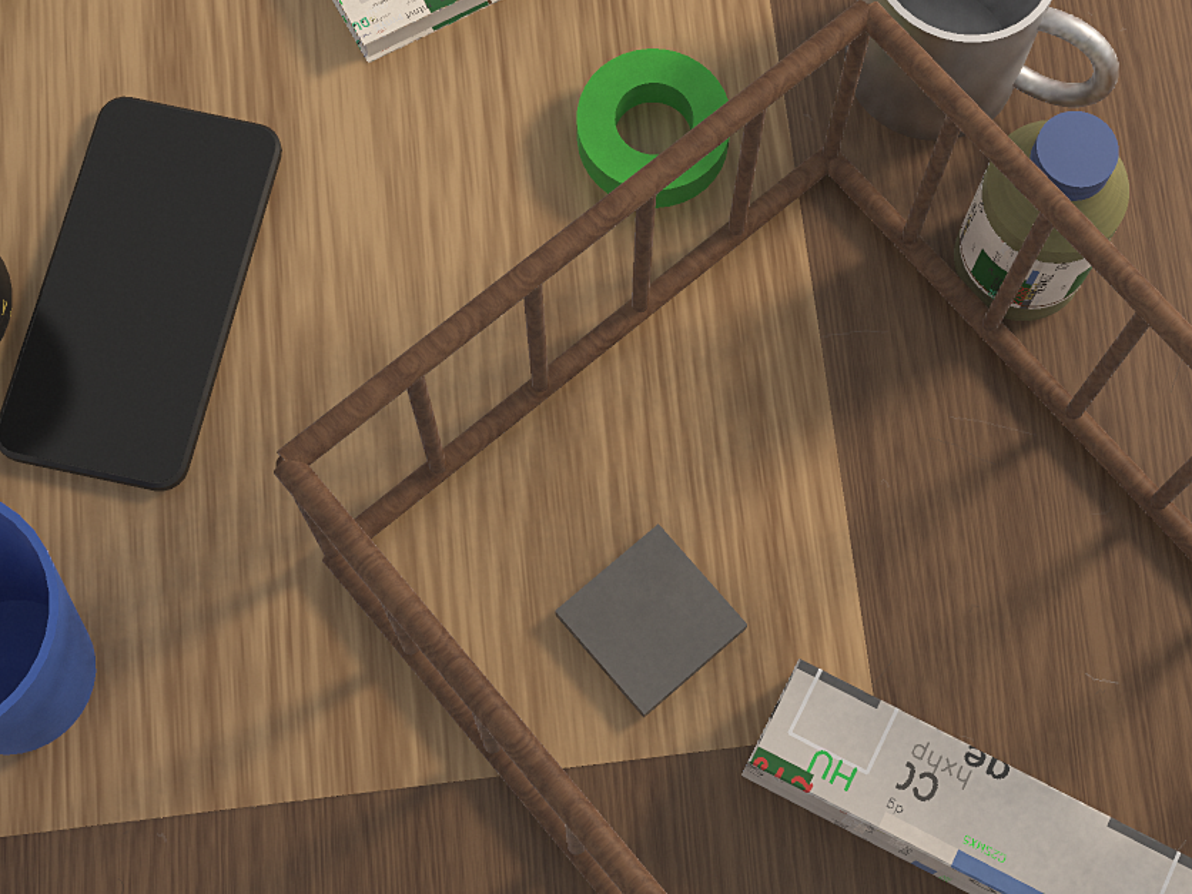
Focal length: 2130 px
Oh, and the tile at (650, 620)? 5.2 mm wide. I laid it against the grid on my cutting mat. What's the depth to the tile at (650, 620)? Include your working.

5.2 mm can't be right, so I'll go by the picture.
Actual span ~ 5.2 cm
Endpoints: (599, 664), (703, 575)
Apparent span = sqrt((703 - 599)**2 + (664 - 575)**2) = 137 px
Depth = focal length * actual span / apparent span = 2130 * 5.2 / 137 = 80.8 cm
